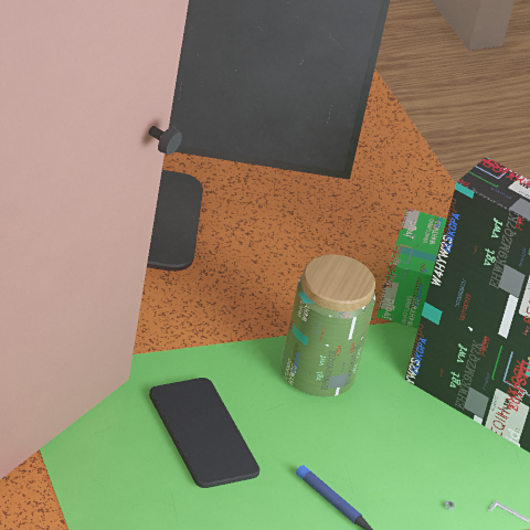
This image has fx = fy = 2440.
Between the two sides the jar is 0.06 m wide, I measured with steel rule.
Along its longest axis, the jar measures 0.11 m.
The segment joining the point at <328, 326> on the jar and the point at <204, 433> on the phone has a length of 0.13 m.
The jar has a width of 0.06 m.
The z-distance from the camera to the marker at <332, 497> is 1.84 m.
